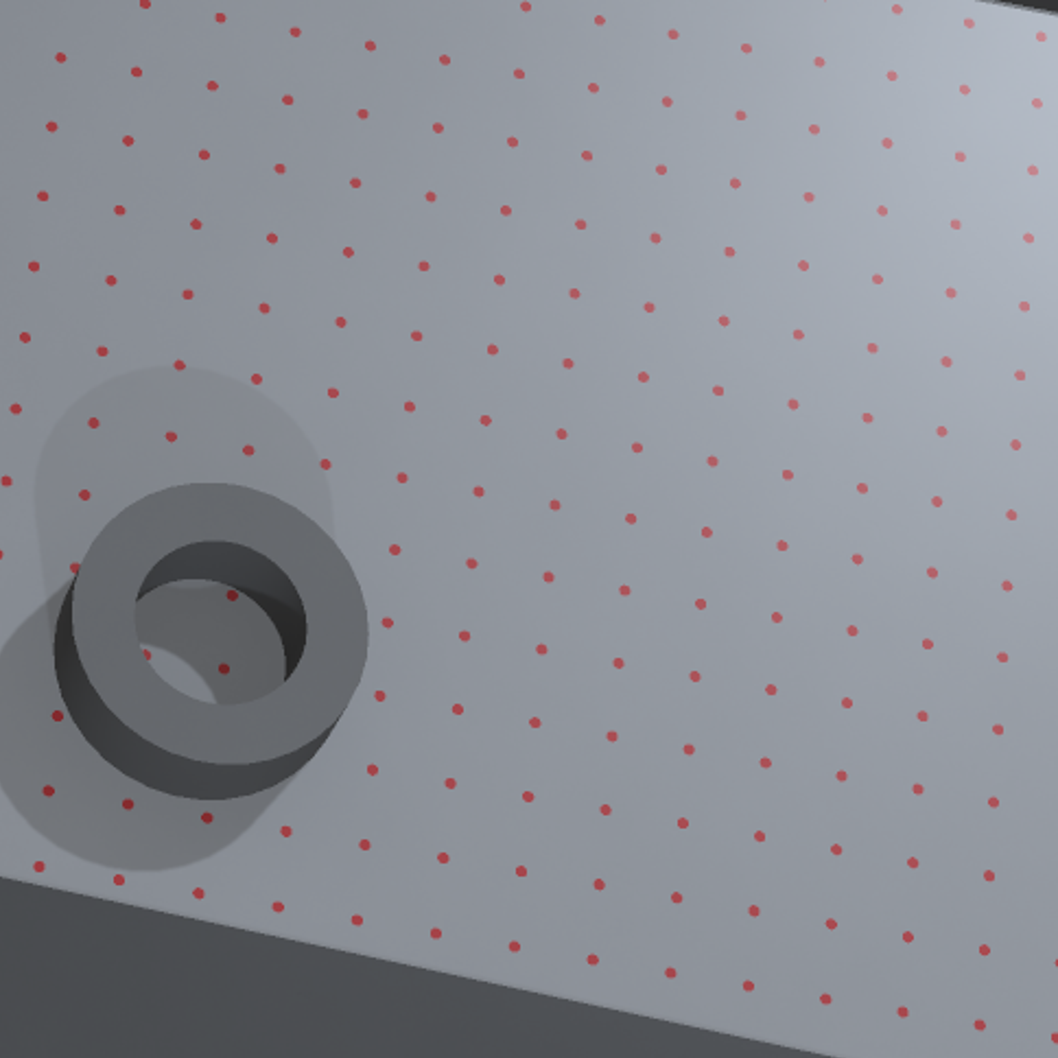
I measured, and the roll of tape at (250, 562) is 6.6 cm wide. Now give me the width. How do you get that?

Physical size = 6.6 cm (given)
No estimate is needed, so the answer is 6.6 cm.
